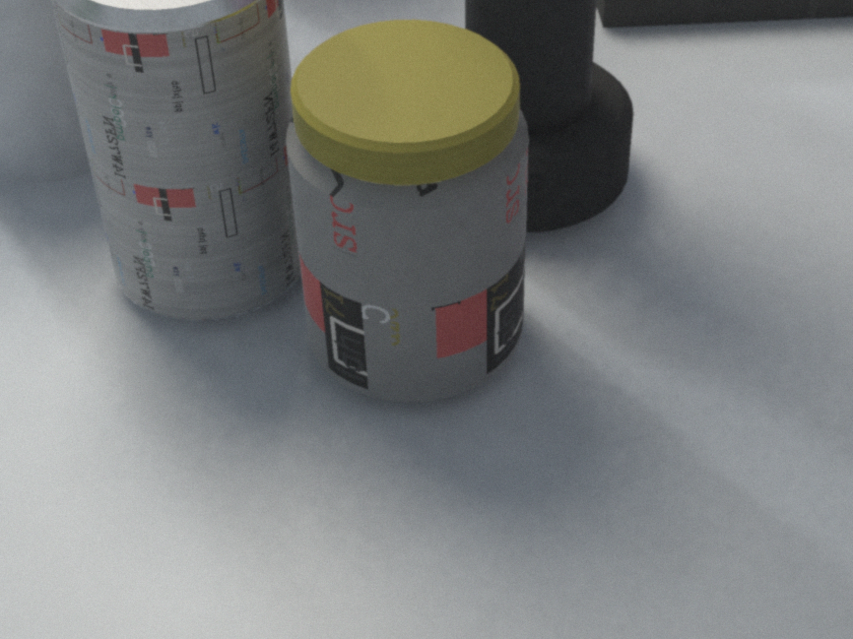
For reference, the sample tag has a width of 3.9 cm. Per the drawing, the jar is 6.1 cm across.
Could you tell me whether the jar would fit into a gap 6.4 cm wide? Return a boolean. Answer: True
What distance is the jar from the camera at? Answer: Approximately 35 cm
